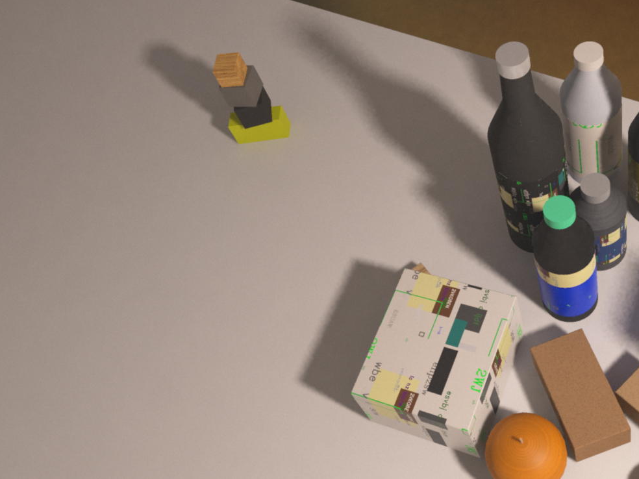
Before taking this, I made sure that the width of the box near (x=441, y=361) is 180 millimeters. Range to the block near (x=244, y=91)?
roughly 1334 millimeters
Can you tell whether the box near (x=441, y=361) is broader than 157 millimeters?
yes
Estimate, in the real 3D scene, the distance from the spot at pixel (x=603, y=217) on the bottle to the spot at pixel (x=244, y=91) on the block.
roughly 596 millimeters
